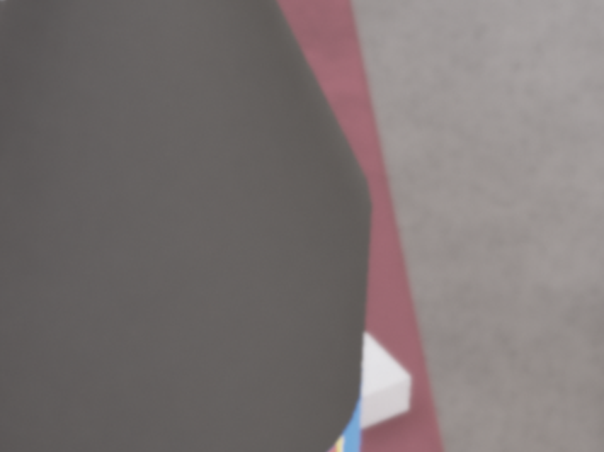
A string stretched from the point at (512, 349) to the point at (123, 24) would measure 1435 millimeters.
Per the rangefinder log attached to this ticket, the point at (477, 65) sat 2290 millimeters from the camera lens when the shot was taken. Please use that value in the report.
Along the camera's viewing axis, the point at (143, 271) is 551 millimeters out.
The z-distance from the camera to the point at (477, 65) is 2290 millimeters.
